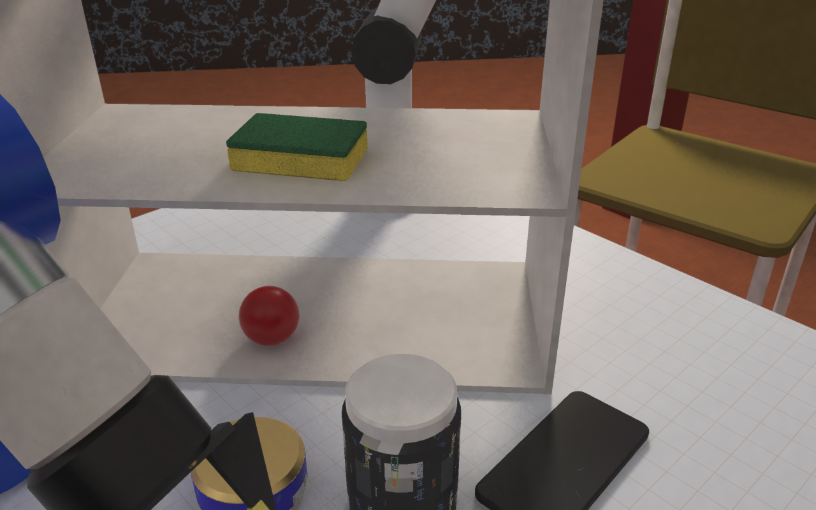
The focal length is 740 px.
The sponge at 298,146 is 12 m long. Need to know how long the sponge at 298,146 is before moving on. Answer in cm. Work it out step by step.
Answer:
12 m can't be right, so I'll go by the picture.
Distance from the camera ≈ 61.7 cm
Endpoints: (226, 141), (365, 151)
Apparent size = √((365 − 226)² + (151 − 141)²) = 139 px
Actual size = distance from the camera × apparent size / focal length = 61.7 × 139 / 740 = 11.6 cm
